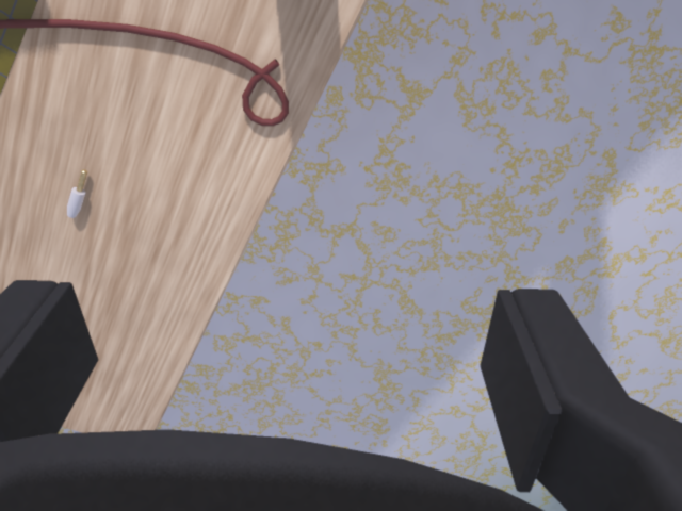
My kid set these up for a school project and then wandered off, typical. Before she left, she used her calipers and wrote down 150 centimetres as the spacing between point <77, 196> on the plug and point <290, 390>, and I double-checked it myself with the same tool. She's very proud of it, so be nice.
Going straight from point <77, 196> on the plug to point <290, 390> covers 150 centimetres.
